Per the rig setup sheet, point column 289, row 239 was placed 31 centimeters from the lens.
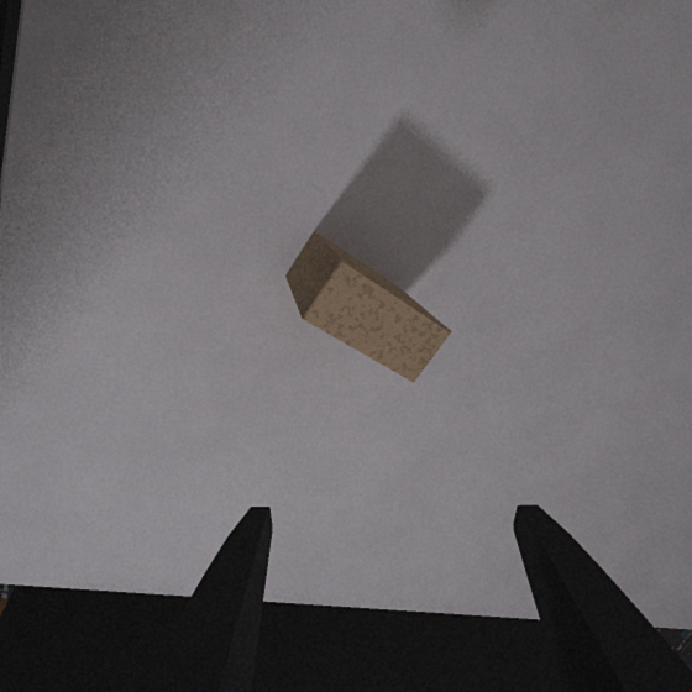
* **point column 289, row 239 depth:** 31 centimeters
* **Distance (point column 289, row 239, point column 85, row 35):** 15 centimeters
